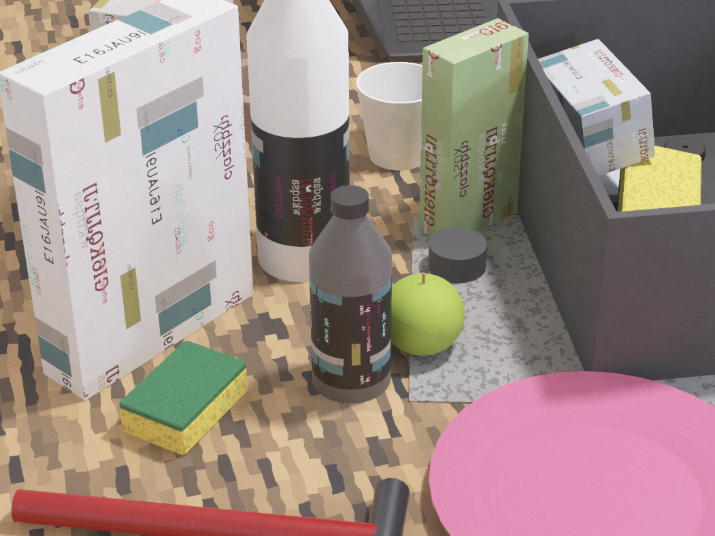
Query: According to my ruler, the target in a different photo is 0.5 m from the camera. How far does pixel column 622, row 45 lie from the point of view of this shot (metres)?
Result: 1.576 metres
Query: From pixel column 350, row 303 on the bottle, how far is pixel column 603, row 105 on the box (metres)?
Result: 0.36 metres
